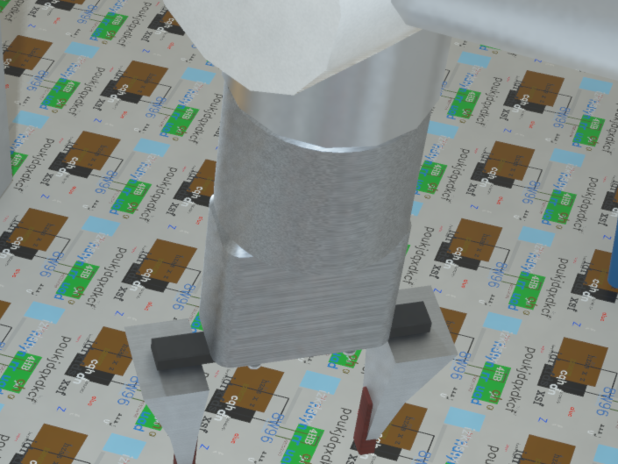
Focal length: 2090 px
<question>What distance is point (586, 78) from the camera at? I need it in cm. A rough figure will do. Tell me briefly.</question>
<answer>Depth: 272 cm.</answer>
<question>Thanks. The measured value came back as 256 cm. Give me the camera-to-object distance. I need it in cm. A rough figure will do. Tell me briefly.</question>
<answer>You said it's 256 cm.</answer>
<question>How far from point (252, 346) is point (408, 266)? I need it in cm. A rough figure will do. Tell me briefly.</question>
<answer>Straight line: 162 cm.</answer>
